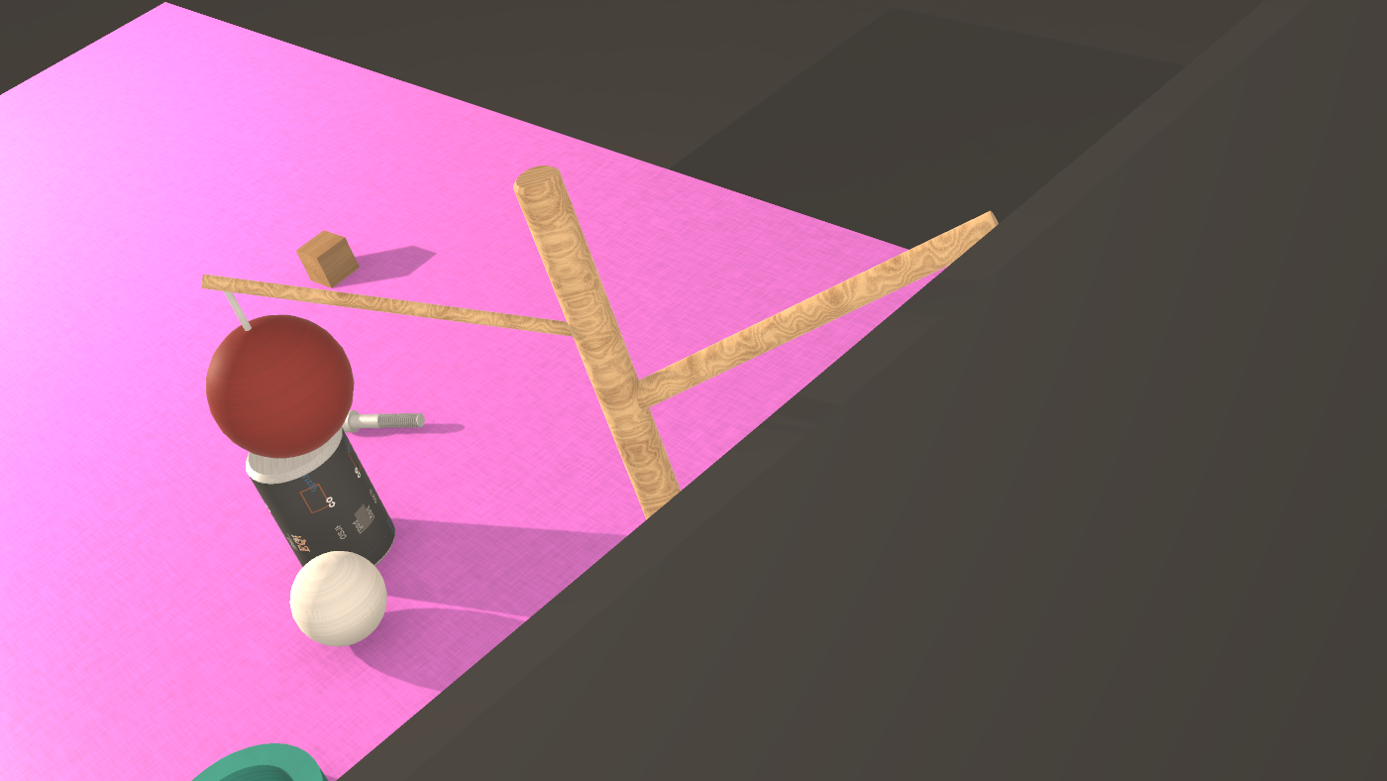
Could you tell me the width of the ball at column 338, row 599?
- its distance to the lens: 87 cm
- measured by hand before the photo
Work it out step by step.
Distance = 87.0 cm (your figure)
Opposite edges: (290, 598), (385, 598)
Apparent size = 385 - 290 = 95 px
Focal length ≈ 1640 px
Physical size = distance * apparent size / focal length = 87.0 * 95 / 1640 = 5.0 cm
